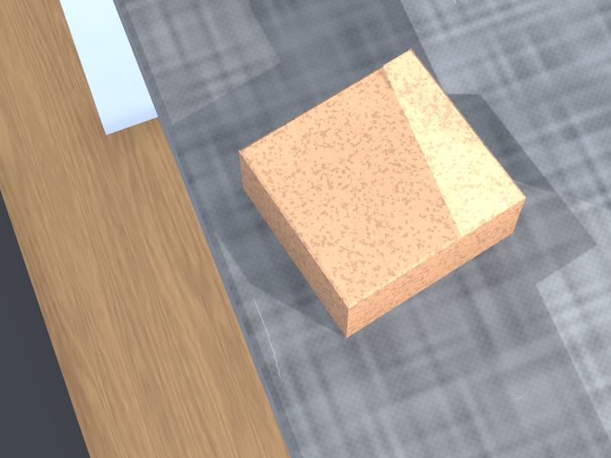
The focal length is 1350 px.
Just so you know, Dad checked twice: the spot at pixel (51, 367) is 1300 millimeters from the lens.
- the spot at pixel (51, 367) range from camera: 1300 millimeters
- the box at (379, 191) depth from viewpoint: 429 millimeters
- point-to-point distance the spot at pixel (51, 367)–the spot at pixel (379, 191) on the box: 923 millimeters
